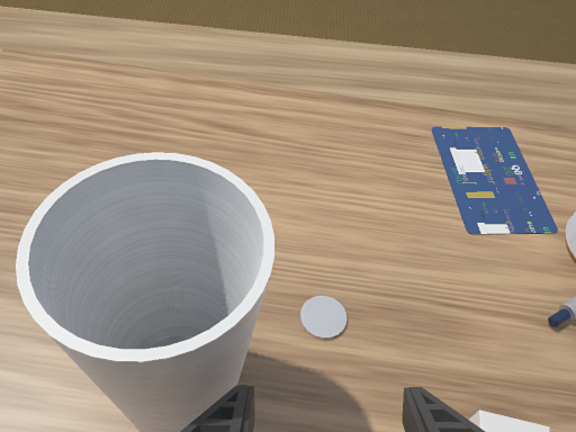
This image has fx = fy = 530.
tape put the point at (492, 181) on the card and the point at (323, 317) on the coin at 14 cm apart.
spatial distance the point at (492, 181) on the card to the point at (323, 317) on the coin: 14 cm
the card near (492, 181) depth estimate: 31.3 cm
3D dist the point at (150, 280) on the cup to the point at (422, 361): 12.7 cm
